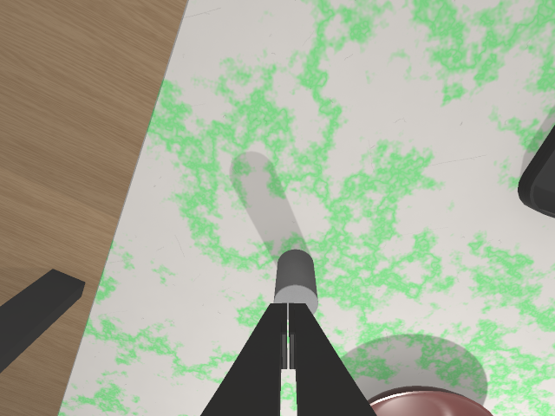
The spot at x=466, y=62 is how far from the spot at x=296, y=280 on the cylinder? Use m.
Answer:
0.211 m
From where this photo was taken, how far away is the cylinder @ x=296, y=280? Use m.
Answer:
0.237 m
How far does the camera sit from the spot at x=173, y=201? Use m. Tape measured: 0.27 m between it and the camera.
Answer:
0.27 m
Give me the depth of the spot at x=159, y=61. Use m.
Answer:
1.043 m
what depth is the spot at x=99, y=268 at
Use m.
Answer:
1.377 m
